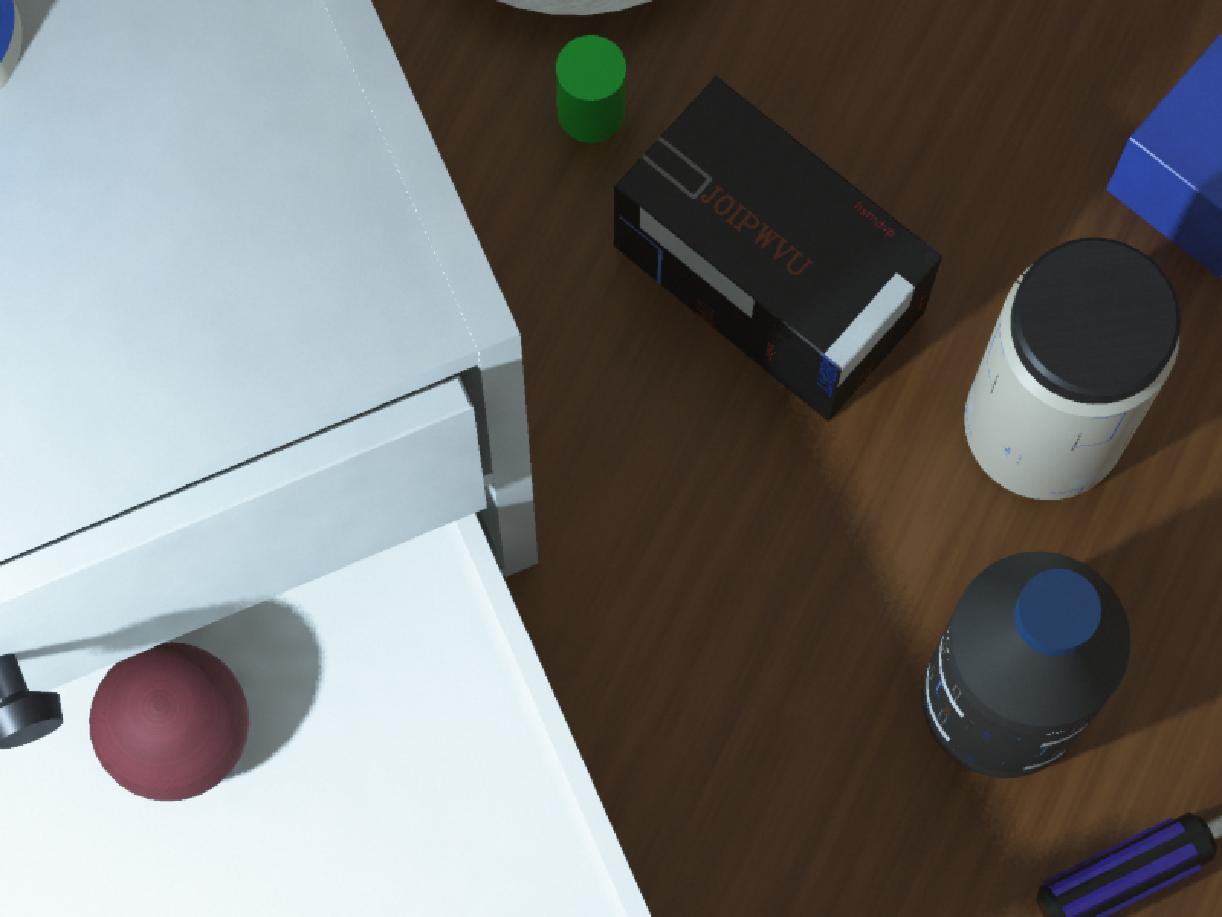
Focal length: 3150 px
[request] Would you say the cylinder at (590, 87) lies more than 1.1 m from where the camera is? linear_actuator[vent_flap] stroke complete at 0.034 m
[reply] Yes.
